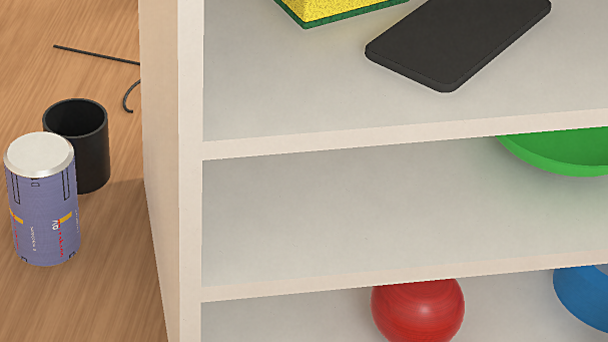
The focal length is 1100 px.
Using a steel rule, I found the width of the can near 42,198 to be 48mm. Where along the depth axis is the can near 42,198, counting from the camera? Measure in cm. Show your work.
Actual size = 4.8 cm, as given
Edge pixels: (9, 202), (76, 195)
Apparent size = √((76 - 9)² + (202 - 195)²) = 67 px
Distance = focal length · actual size / apparent size = 1100 · 4.8 / 67 = 78.8 cm
